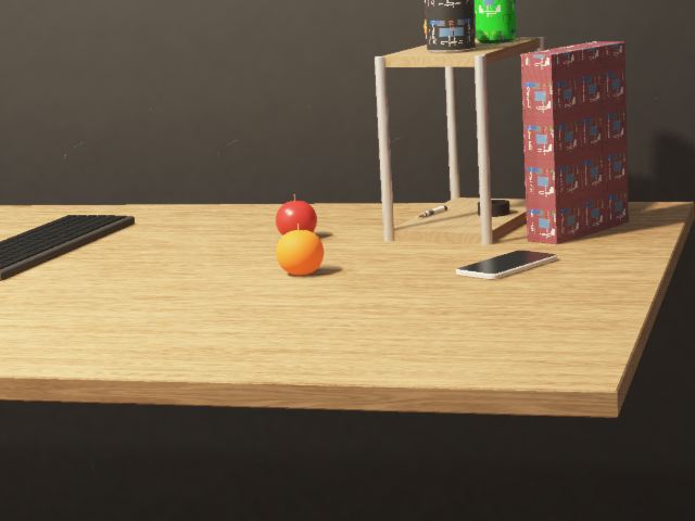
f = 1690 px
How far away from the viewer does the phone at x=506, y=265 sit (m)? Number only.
2.36
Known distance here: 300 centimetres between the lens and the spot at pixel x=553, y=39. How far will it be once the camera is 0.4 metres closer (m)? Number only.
2.6
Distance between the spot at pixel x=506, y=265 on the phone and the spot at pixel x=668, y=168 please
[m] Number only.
0.75
